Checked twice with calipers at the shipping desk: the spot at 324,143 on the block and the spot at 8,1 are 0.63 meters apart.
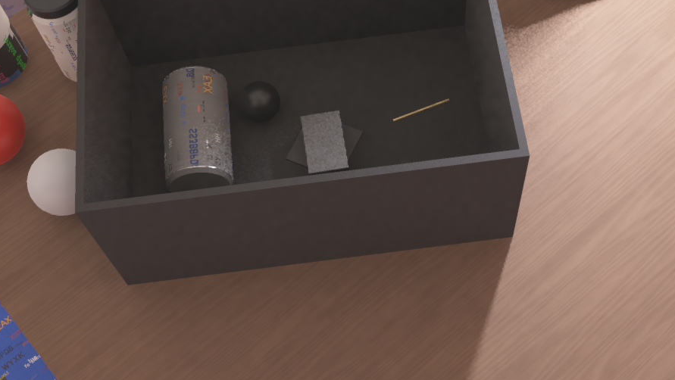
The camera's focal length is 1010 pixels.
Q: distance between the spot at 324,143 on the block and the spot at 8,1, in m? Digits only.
0.63

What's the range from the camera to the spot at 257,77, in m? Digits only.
0.929

